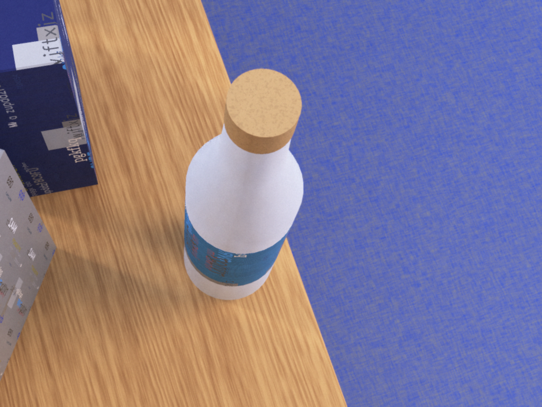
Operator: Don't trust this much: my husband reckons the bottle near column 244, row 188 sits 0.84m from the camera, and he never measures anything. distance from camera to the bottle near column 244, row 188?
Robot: It's about 0.353m away.
